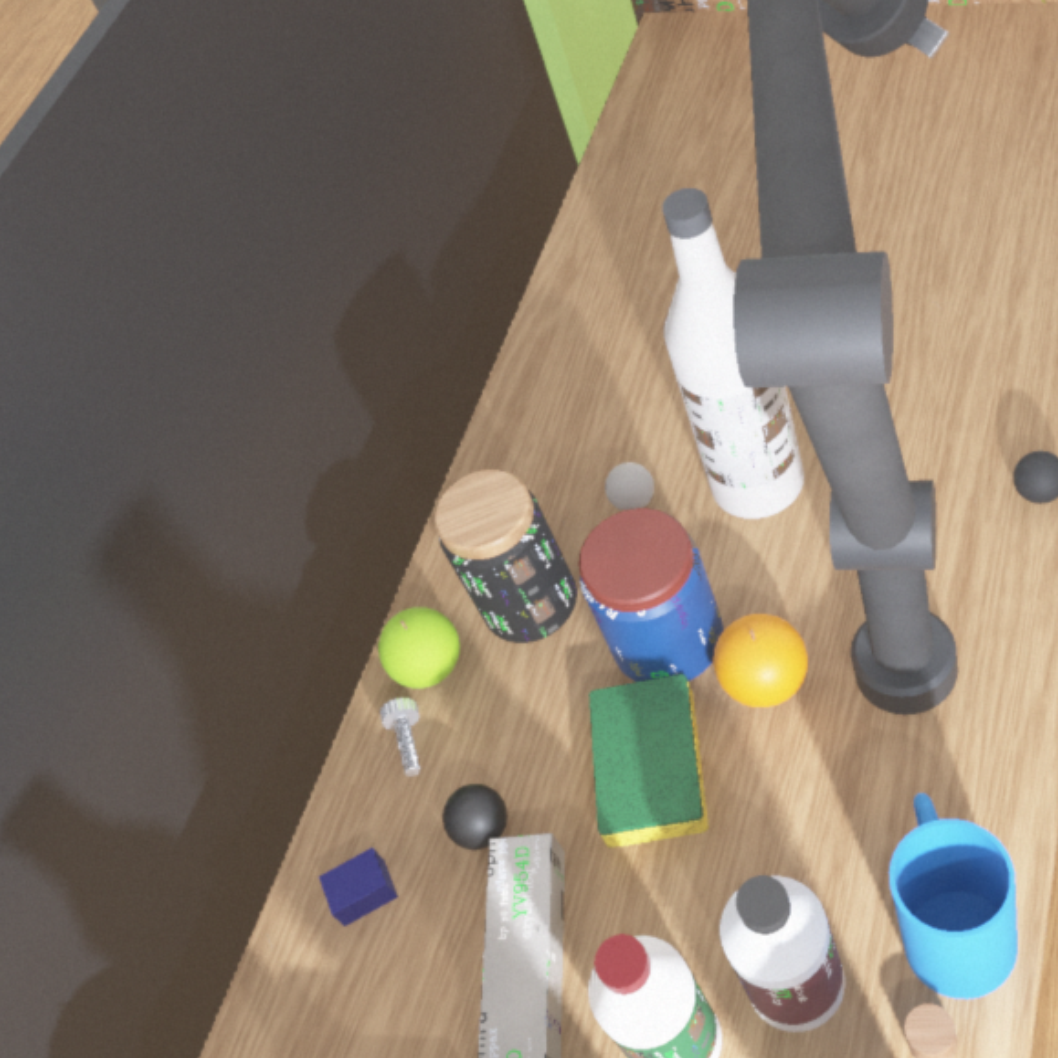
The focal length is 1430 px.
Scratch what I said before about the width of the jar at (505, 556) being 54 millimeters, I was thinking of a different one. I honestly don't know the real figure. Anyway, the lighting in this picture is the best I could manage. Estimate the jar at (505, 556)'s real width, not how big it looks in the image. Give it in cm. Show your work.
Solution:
Depth ≈ 103.9 cm
Opposite edges: (461, 578), (551, 533)
Size in pixels = √((551 - 461)² + (578 - 533)²) = 101 px
Real size = depth · size in pixels / focal length = 103.9 · 101 / 1430 = 7.3 cm
